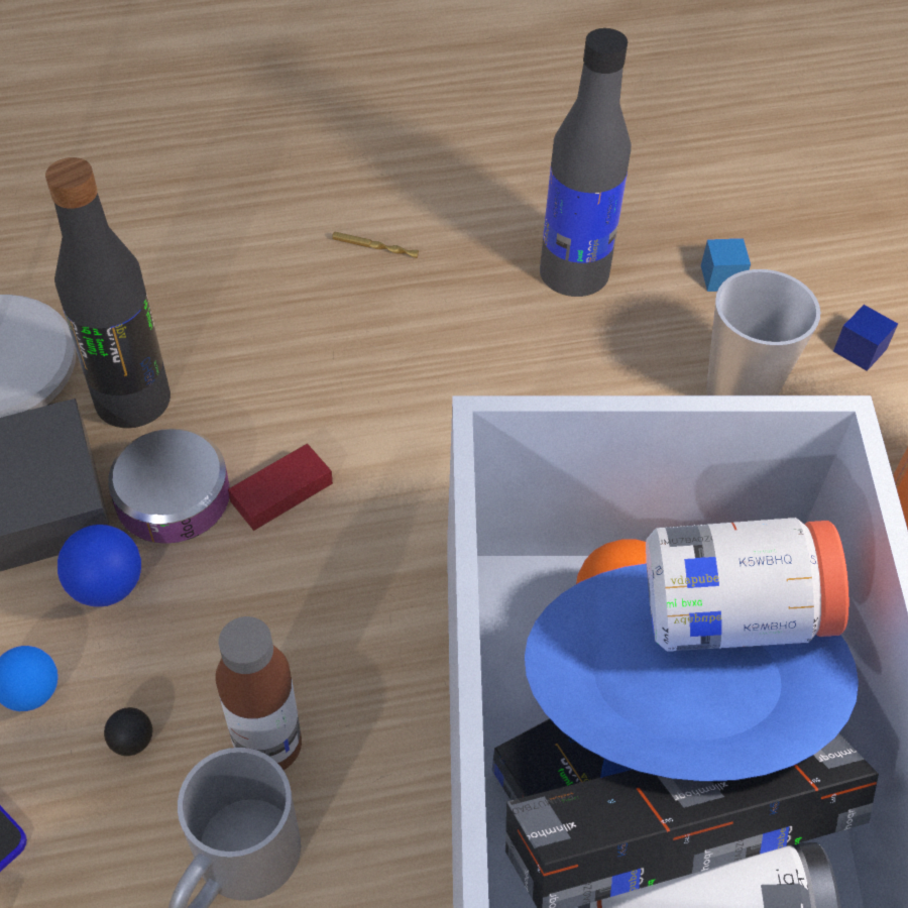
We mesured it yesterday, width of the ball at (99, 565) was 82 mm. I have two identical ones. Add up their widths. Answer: 164 mm
